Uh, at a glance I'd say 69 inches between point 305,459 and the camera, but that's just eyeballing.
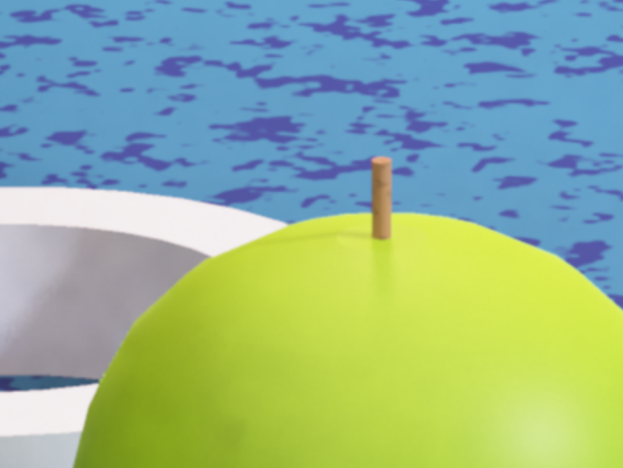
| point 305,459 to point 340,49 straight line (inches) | 14.4 |
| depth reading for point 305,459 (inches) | 34.5 |
